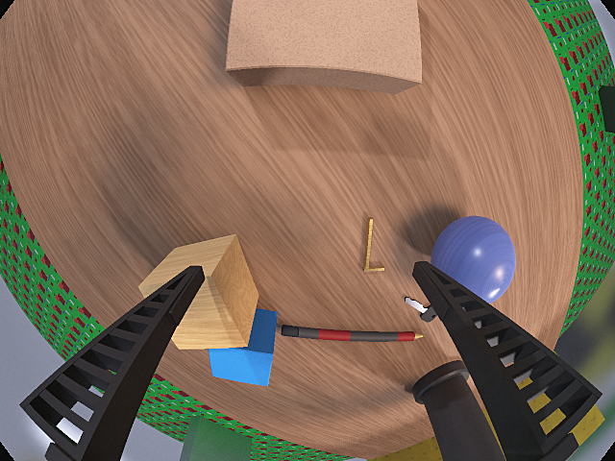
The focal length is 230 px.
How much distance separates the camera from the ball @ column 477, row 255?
11.1 centimetres

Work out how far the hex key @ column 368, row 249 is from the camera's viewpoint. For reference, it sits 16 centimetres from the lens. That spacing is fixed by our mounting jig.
16 centimetres

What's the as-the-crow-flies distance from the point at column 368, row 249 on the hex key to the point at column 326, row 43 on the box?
13.1 centimetres

